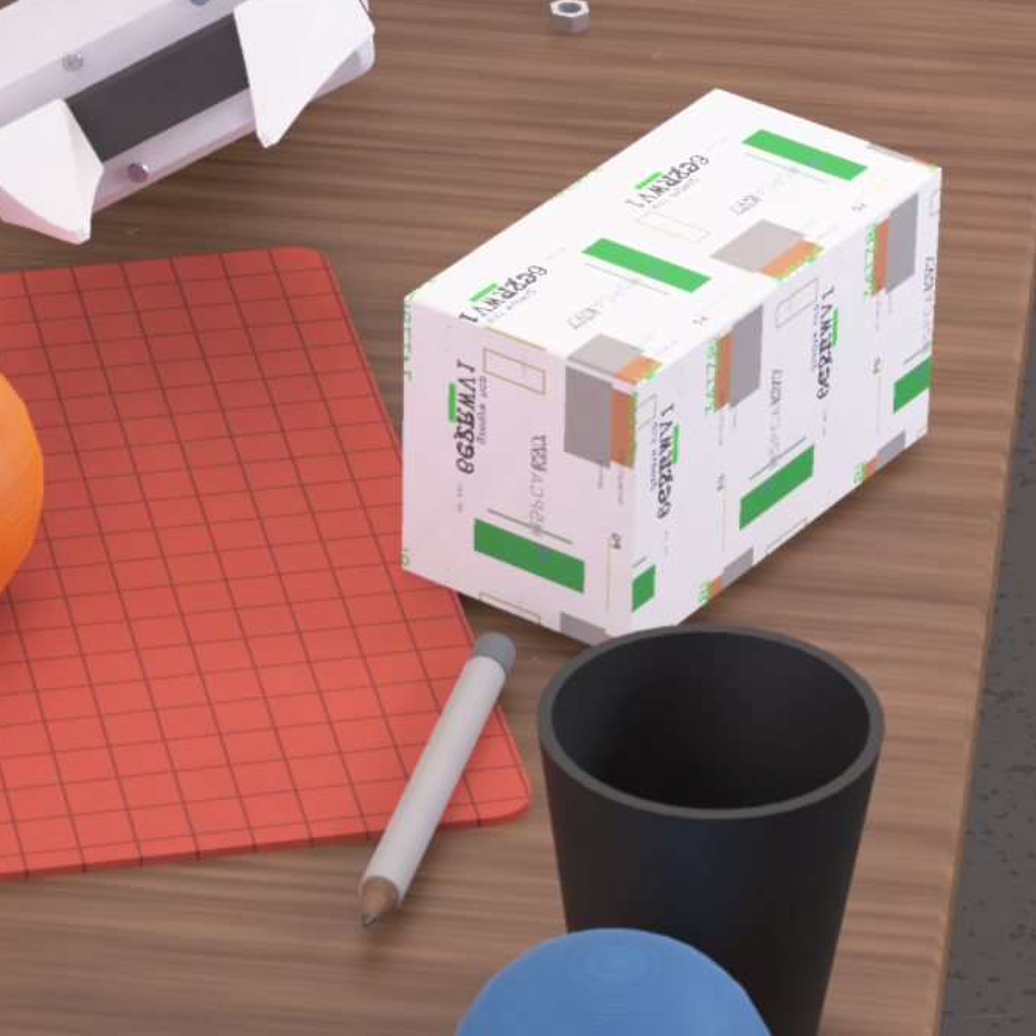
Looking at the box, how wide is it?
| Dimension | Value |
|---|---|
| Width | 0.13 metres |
0.13 metres
